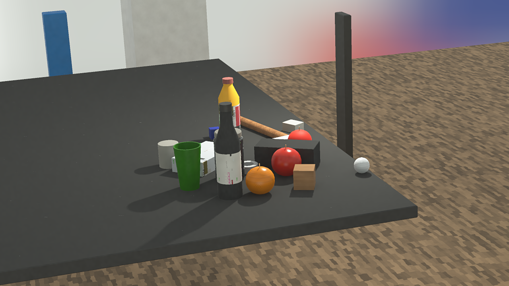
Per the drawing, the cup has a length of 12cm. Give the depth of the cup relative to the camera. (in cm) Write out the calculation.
True size = 12.0 cm (from the question)
Opposite edges: (186, 142), (186, 190)
Size in the image = 190 - 142 = 48 px
Focal length ≈ 940 px
Distance from the camera = focal length * true size / size in the image = 940 * 12.0 / 48 = 235.0 cm
